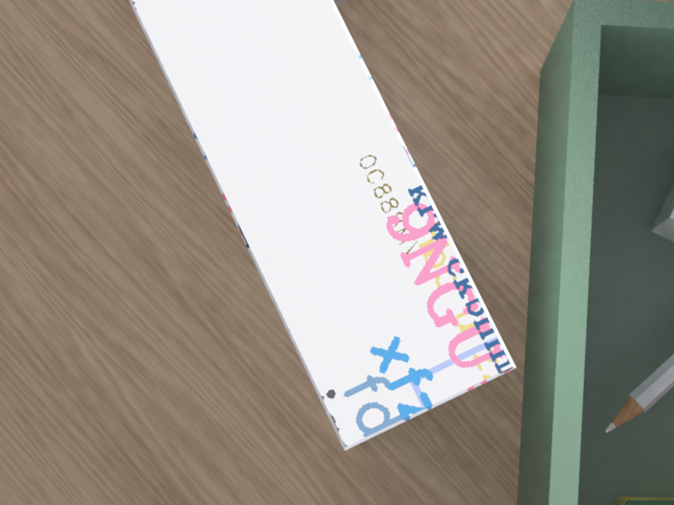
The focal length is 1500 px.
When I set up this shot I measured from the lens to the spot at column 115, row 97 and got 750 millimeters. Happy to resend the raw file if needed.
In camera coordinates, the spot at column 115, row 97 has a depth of 750 millimeters.
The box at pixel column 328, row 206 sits 457 millimeters from the camera.
